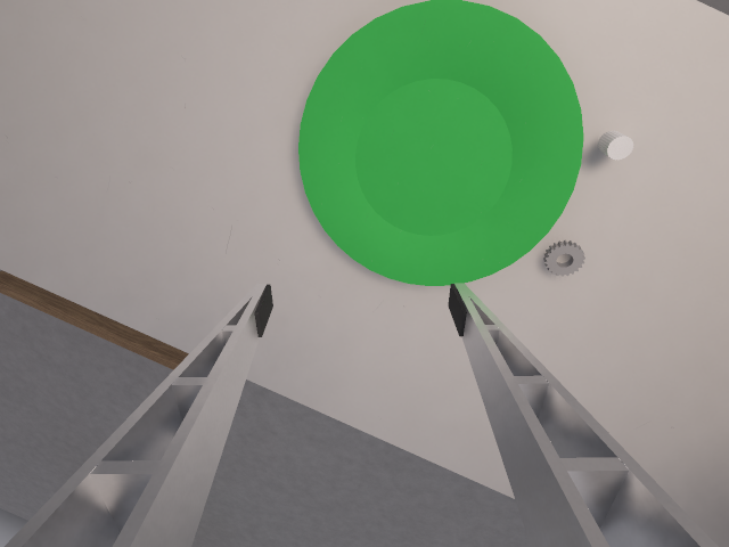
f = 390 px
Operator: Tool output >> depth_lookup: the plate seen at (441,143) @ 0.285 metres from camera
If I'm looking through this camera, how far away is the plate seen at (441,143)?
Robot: 0.285 metres
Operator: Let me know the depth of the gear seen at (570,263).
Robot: 0.308 metres
